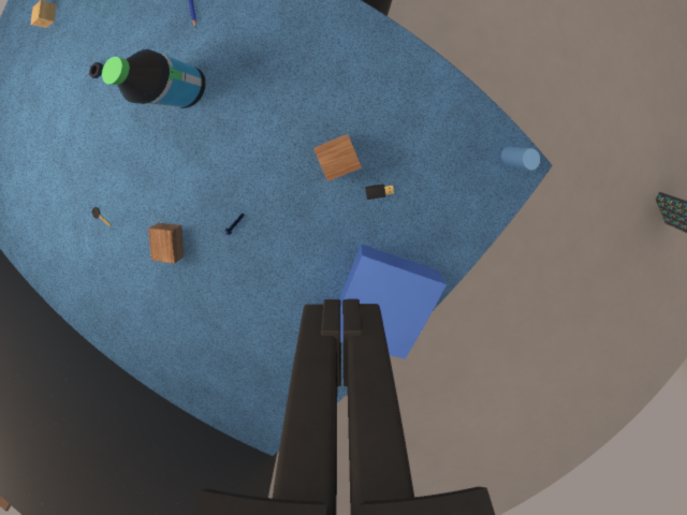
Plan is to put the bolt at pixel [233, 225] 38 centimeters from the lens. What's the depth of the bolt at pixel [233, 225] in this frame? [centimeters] 44 centimeters
